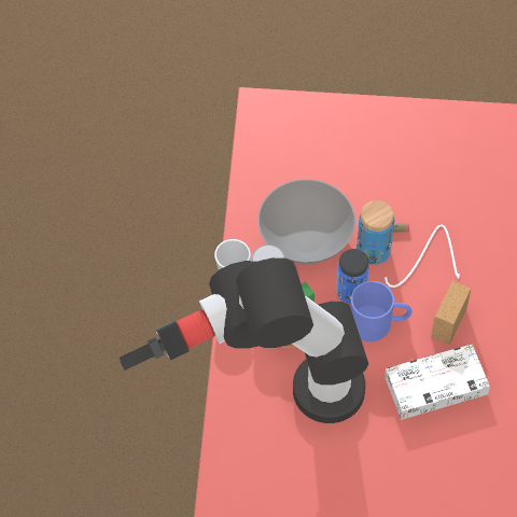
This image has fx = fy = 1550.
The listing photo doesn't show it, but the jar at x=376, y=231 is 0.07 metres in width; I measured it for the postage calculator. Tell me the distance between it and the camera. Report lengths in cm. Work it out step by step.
True size: about 7.0 cm (given)
Edge pixels: (357, 230), (392, 234)
Size in pixels = sqrt((392 - 357)^2 + (234 - 230)^2) = 35 px
Distance from the camera = focal length * true size / size in pixels = 1550 * 7.0 / 35 = 310.0 cm
